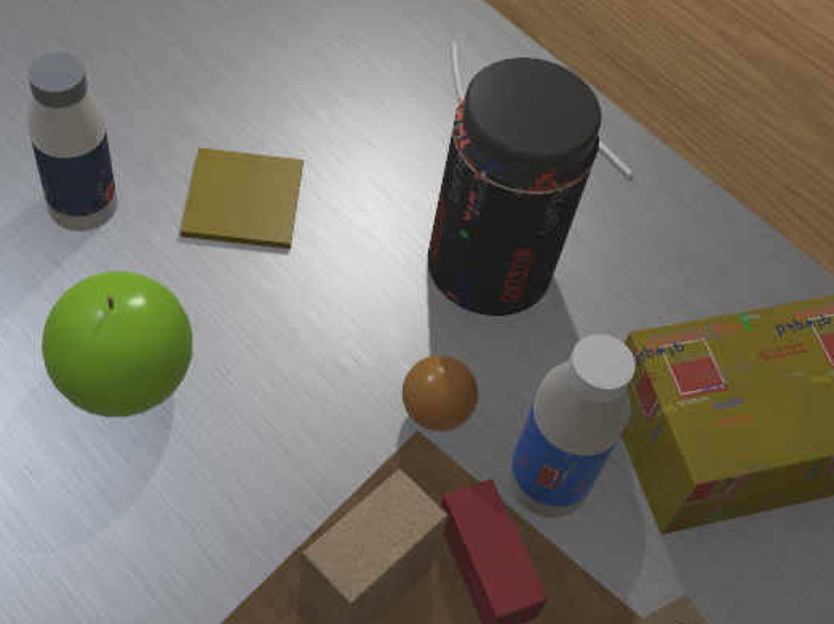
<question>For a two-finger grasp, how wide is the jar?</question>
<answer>Around 75mm.</answer>
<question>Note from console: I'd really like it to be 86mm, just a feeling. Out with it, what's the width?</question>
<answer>Around 75mm.</answer>
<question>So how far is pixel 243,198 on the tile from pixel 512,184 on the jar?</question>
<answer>Around 206mm.</answer>
